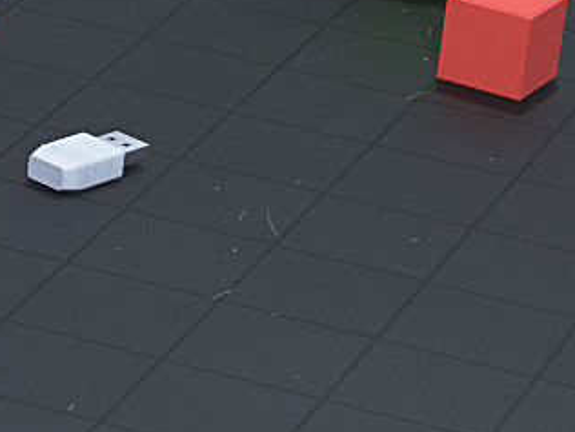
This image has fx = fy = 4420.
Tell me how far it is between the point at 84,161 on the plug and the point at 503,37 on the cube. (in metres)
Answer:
~0.156 meters
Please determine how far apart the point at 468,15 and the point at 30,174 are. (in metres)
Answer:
~0.162 meters
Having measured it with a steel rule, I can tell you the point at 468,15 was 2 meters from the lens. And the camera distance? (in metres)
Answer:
2 meters
